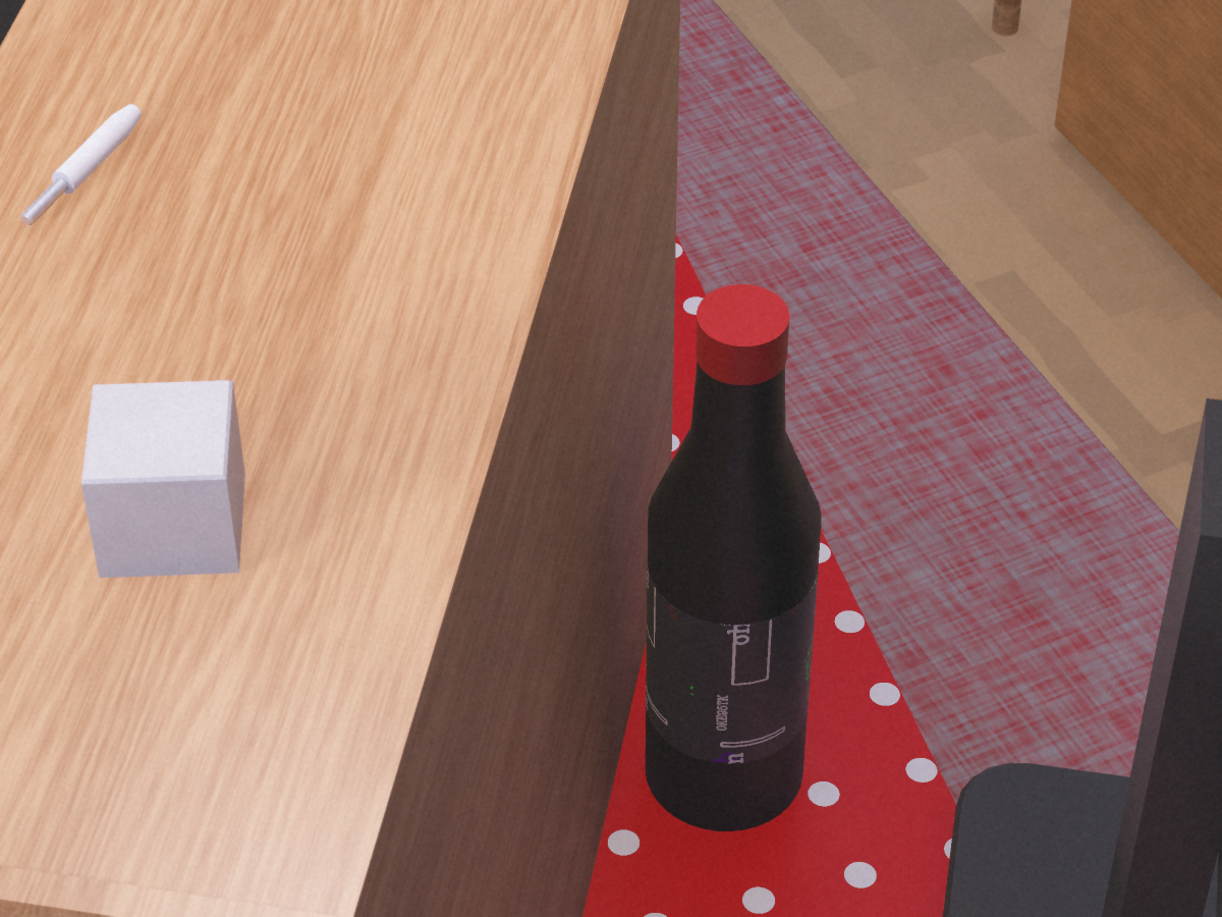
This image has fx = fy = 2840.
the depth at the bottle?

Approximately 961 mm.

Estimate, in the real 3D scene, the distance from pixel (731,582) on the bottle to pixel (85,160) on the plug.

It's about 283 mm.

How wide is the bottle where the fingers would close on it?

Something like 58 mm.

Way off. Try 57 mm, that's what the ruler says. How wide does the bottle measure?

You said it's 57 mm.

